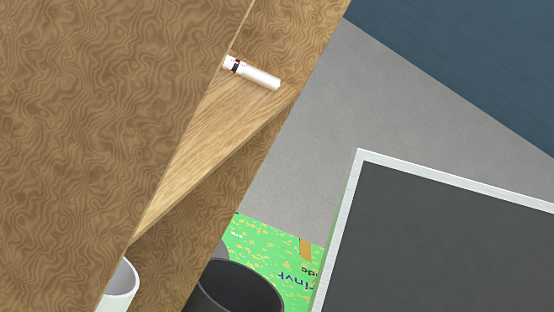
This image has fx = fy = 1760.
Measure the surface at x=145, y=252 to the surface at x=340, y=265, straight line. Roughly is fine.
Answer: 0.2 m
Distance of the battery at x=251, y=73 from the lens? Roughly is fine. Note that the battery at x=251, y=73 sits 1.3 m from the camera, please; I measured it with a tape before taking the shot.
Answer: 1.3 m
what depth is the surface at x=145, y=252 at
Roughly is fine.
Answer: 1.4 m
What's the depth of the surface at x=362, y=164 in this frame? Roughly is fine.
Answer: 1.5 m
